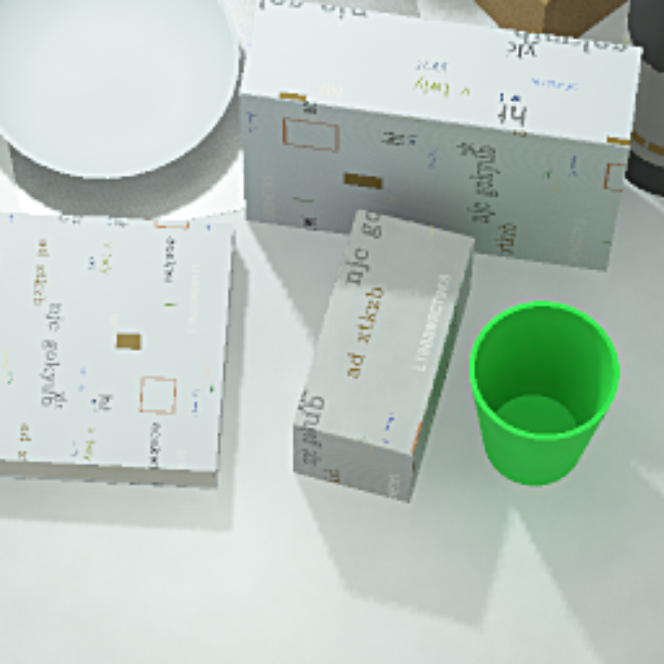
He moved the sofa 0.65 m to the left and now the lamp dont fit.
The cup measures 0.08 m across.
